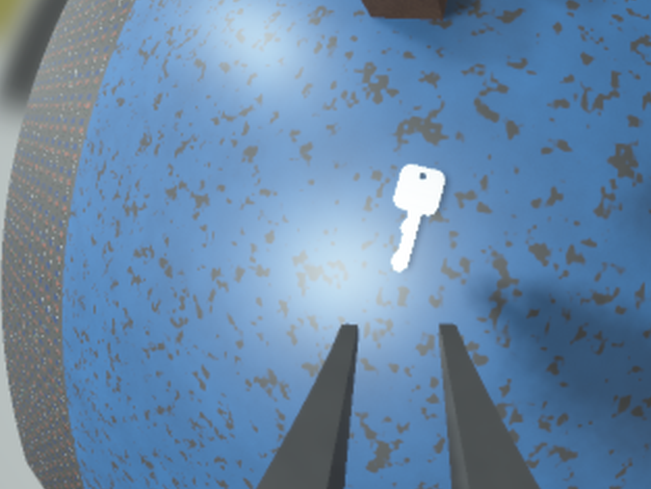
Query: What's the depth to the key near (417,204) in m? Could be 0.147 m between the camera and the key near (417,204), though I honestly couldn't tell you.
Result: About 0.165 m.
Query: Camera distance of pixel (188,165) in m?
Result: 0.236 m from the camera.
